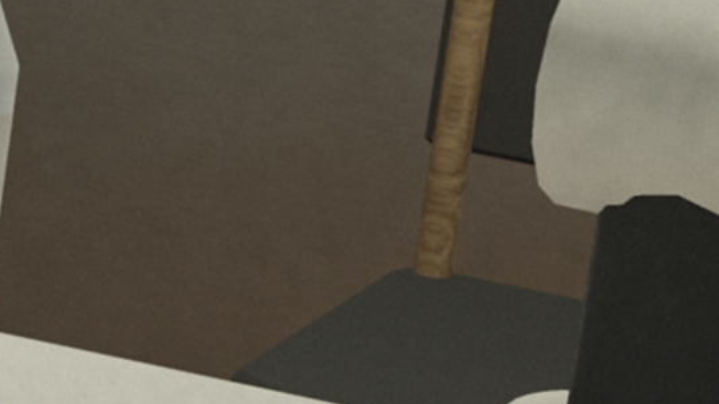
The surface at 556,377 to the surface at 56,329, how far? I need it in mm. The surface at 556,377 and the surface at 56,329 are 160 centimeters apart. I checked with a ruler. 1600mm
